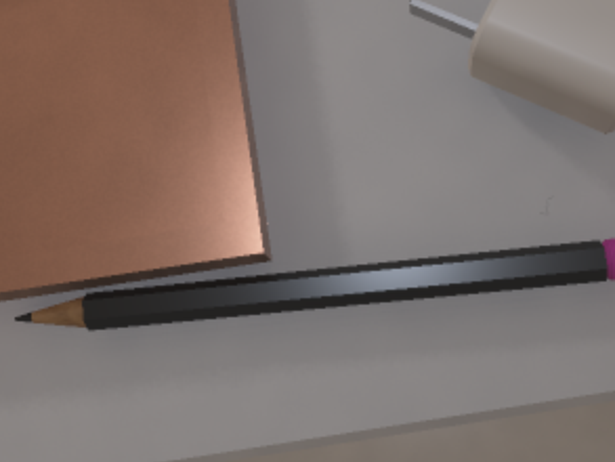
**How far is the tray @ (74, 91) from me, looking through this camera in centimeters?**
26.2

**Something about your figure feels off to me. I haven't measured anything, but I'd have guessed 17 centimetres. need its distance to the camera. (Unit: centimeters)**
26.2

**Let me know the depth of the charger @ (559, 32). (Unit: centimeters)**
22.7

